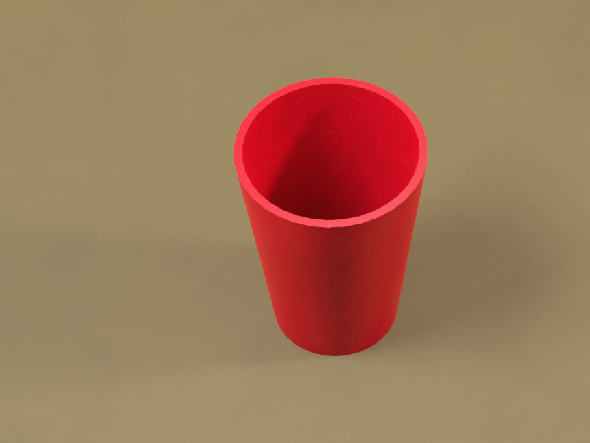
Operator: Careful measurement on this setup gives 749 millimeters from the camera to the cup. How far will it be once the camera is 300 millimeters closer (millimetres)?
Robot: That would be 449 millimeters.
